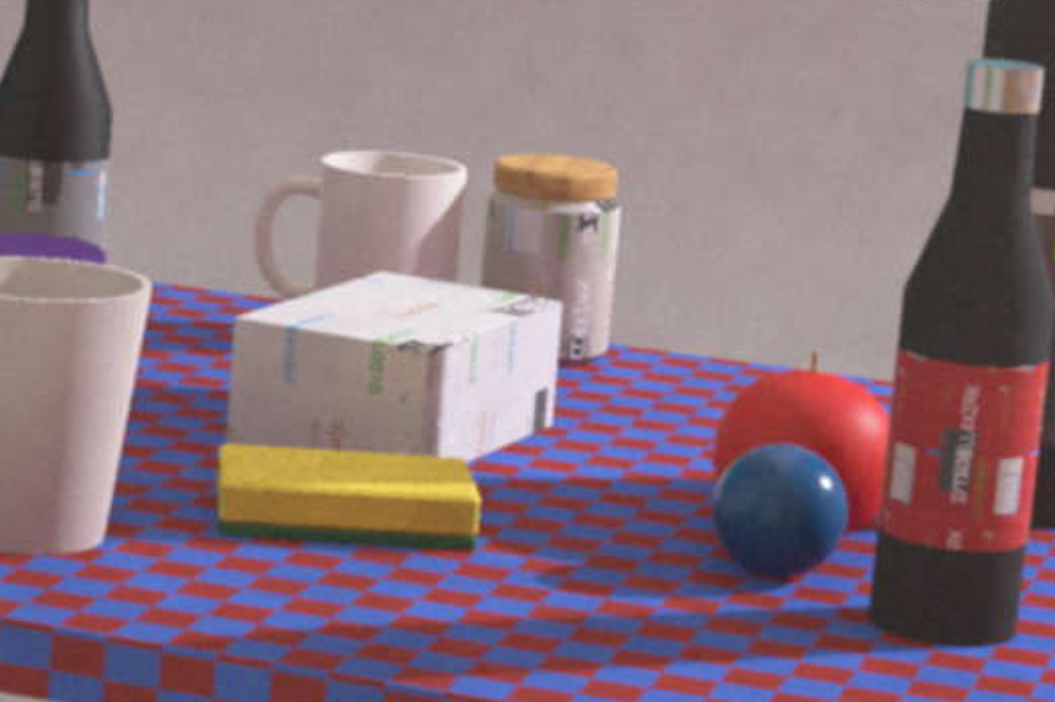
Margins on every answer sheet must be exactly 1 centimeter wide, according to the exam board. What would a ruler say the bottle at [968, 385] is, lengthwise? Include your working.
Distance from the camera: about 143.7 cm
Edges: (939, 644), (1006, 62)
Size in the image = sqrt((1006 - 939)^2 + (644 - 62)^2) = 586 px
Focal length: about 3630 px
Real size = distance from the camera * size in the image / focal length = 143.7 * 586 / 3630 = 23.2 cm
